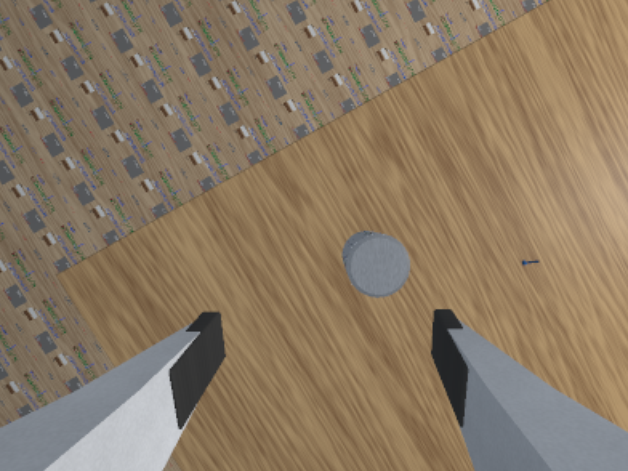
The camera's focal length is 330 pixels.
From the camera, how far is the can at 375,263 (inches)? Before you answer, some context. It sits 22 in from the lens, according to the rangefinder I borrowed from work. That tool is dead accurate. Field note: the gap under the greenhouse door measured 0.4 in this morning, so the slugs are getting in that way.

22

